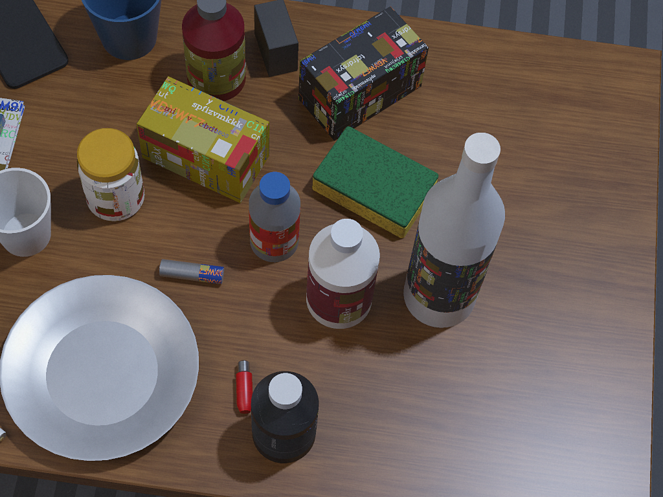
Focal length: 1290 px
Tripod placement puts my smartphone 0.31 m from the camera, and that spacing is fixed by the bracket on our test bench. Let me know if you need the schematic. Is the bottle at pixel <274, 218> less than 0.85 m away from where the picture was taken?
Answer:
no
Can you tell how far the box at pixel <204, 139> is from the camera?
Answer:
about 1.34 m
